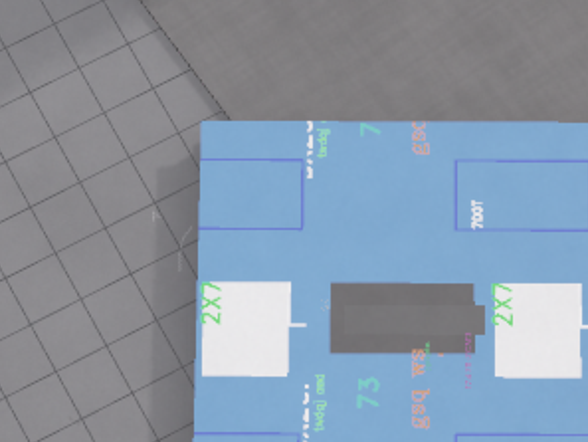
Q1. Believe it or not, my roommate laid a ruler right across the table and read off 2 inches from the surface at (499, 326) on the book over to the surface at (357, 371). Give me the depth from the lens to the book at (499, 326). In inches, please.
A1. 46.2

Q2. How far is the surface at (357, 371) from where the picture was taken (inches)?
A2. 46

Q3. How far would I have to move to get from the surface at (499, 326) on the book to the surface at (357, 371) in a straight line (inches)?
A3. 2

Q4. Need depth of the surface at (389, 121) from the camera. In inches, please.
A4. 47.3

